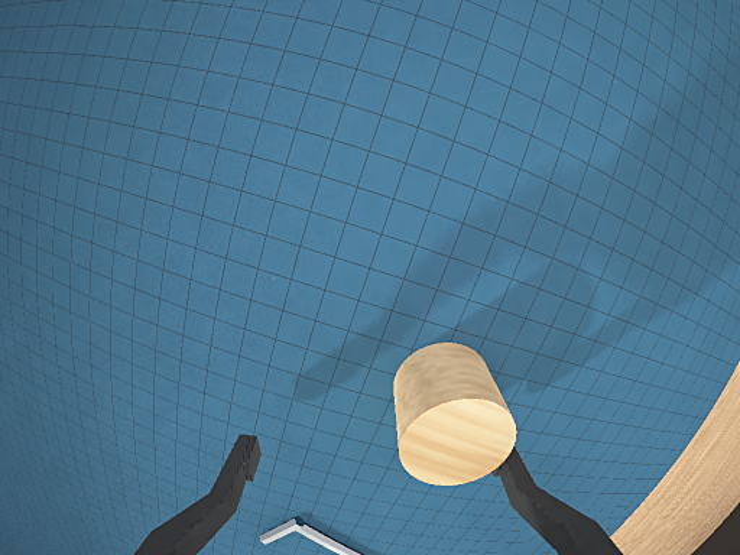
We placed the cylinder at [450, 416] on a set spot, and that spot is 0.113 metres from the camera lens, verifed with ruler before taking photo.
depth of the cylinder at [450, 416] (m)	0.113
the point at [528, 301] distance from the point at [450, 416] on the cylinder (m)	0.059
